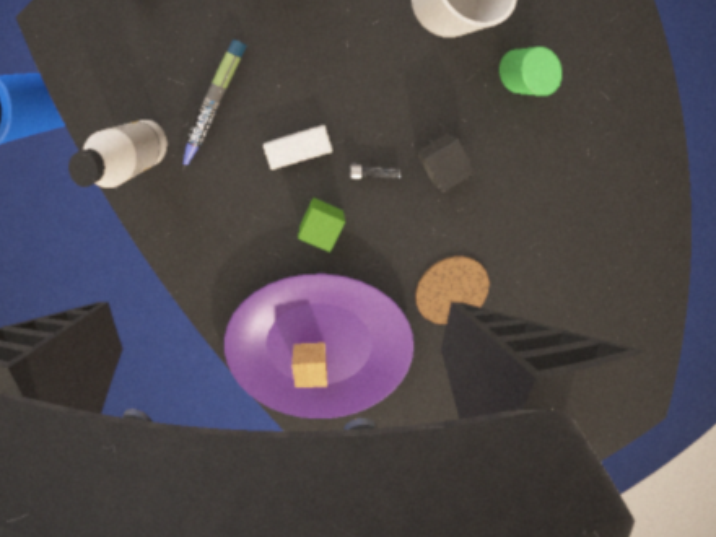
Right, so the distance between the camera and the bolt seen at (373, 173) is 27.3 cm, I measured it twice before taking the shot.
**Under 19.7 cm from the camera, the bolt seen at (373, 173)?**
No

